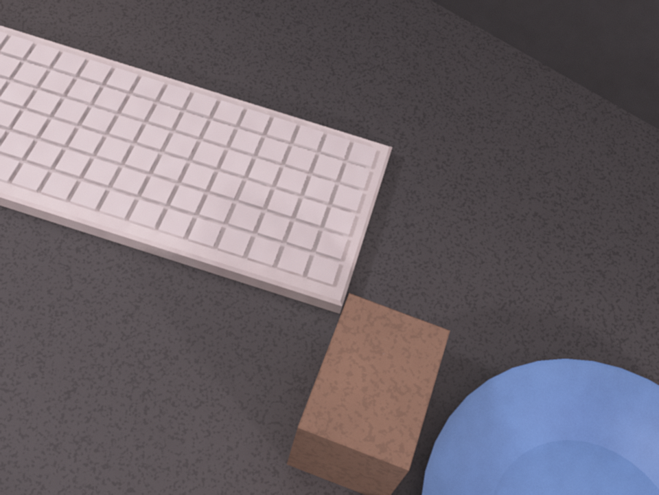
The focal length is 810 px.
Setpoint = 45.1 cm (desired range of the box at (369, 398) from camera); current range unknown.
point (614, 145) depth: 59.9 cm
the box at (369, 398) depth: 40.3 cm
